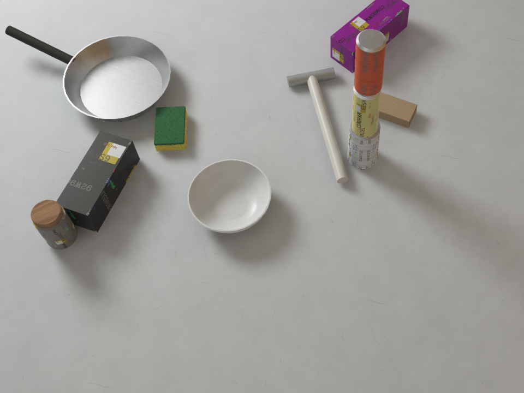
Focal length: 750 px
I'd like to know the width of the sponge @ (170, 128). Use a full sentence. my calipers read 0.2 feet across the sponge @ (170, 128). The physical width of the sponge @ (170, 128) comes out to 0.2 feet.
